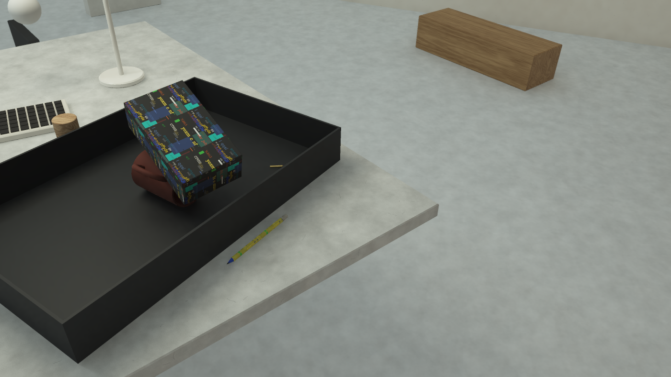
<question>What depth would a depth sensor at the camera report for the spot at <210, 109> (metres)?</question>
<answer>The camera sees the spot at <210, 109> at a depth of 1.255 m.</answer>
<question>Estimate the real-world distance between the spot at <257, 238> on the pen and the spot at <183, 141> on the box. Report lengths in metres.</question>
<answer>The segment joining the spot at <257, 238> on the pen and the spot at <183, 141> on the box has a length of 0.197 m.</answer>
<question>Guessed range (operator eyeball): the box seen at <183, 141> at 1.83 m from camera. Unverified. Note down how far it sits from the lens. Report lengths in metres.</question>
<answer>The box seen at <183, 141> sits 0.874 m from the camera.</answer>
